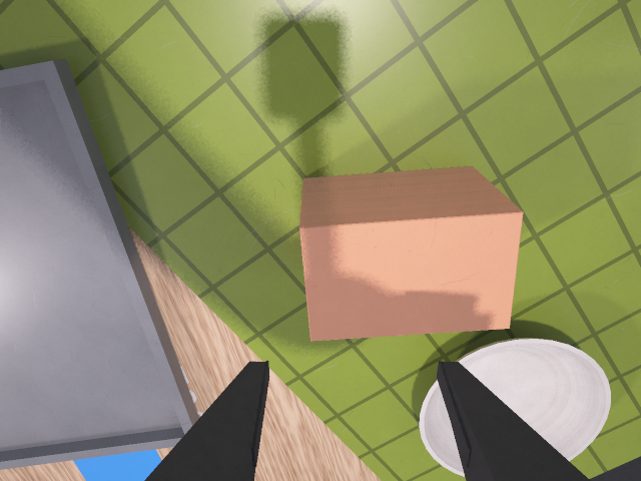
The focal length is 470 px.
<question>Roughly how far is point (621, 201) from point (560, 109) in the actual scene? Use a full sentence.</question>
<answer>Measured point to point, point (621, 201) and point (560, 109) are 6.7 cm apart.</answer>
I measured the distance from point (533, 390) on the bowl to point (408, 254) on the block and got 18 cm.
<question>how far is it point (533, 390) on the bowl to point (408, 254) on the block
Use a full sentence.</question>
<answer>In the real scene, point (533, 390) on the bowl and point (408, 254) on the block are separated by 18 cm, point to point.</answer>
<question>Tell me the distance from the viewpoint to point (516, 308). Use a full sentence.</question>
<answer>Measured from the camera, point (516, 308) is 28.6 cm away.</answer>
